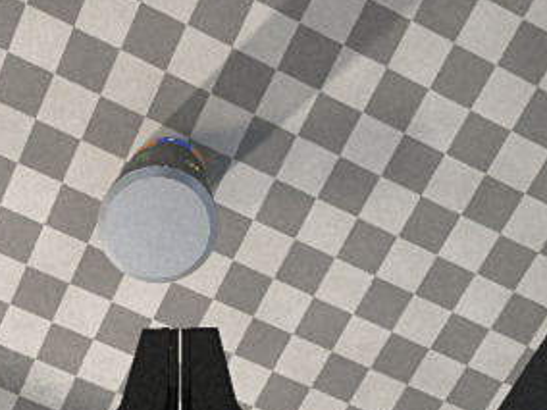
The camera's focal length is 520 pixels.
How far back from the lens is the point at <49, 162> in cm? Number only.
32.9
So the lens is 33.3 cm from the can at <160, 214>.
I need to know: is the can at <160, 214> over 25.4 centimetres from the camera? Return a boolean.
true
